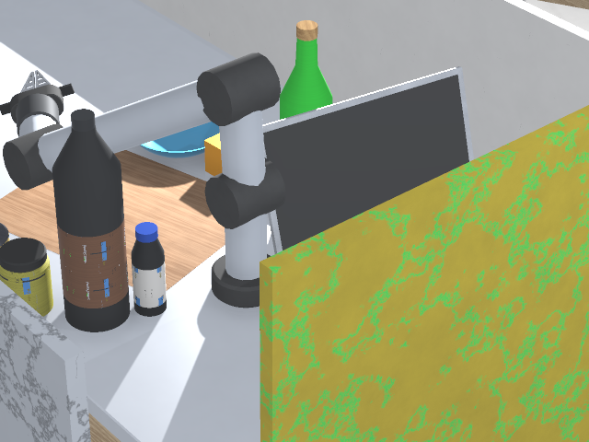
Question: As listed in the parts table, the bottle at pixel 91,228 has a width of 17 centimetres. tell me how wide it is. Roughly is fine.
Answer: 17 centimetres

